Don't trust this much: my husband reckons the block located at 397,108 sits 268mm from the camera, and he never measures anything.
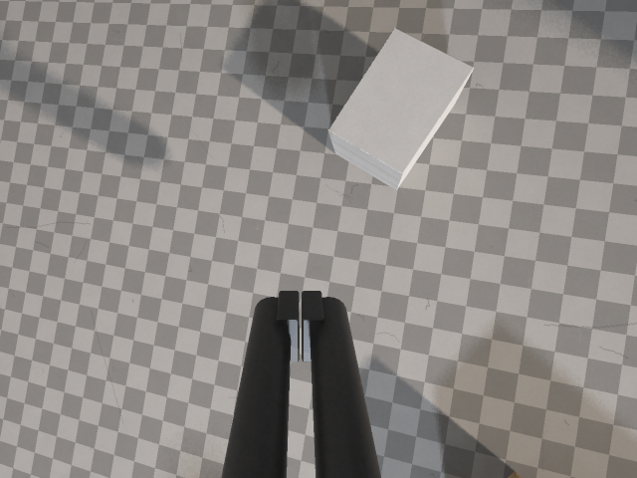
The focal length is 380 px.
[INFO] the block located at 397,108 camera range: 145mm
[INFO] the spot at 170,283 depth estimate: 190mm
